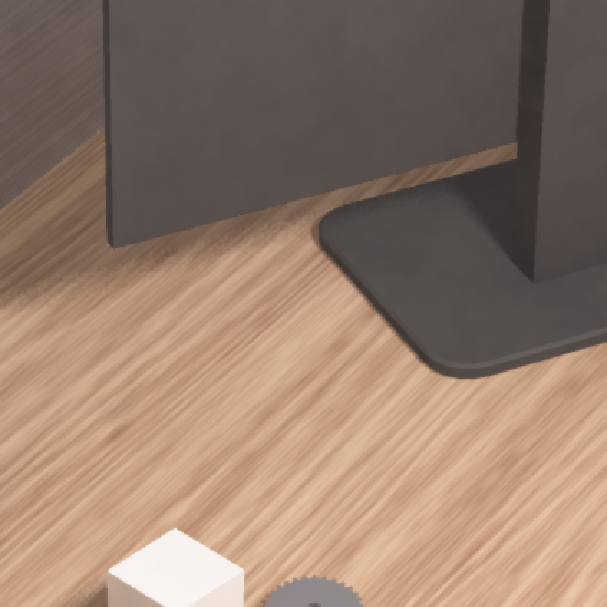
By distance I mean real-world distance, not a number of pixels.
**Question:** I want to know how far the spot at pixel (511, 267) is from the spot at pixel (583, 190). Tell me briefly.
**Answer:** Around 0.06 metres, point to point.

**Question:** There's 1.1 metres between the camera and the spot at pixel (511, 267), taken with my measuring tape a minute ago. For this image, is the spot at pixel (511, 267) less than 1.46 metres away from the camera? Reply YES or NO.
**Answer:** YES.

